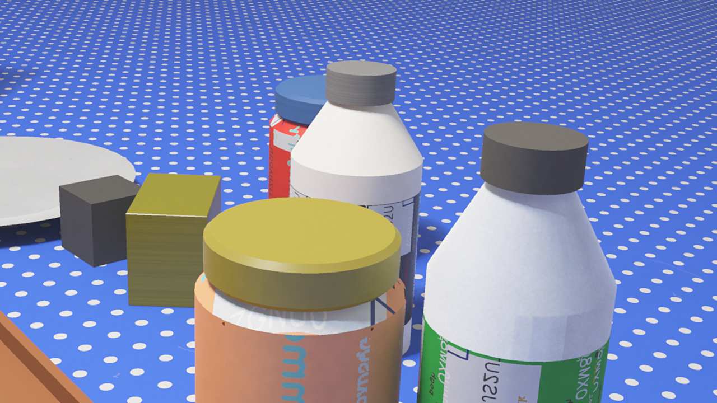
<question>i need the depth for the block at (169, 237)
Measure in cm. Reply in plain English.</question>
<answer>Estimated at 50cm.</answer>
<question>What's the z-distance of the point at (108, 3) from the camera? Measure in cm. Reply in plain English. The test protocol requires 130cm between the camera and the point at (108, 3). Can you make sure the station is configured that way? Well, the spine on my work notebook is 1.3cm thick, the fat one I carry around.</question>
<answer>Around 135cm.</answer>
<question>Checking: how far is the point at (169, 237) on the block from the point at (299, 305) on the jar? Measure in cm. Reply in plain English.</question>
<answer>Around 22cm, point to point.</answer>
